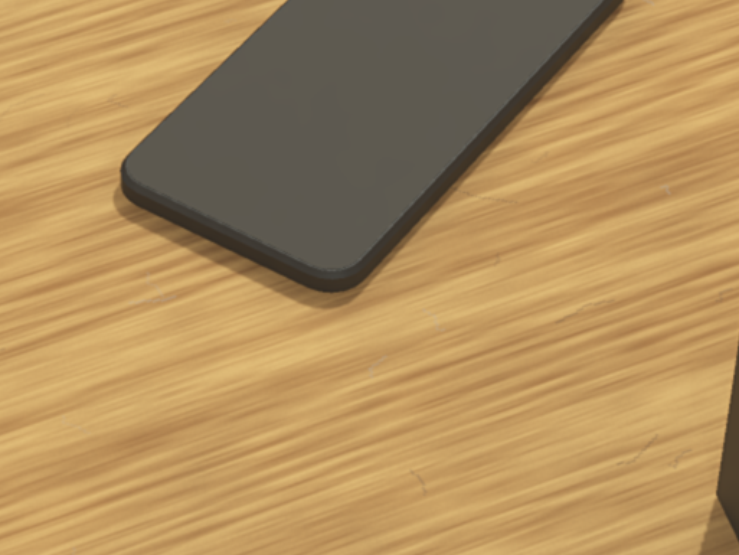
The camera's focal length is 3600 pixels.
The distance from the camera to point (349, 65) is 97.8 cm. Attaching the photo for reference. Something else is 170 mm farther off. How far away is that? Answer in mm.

1148 mm

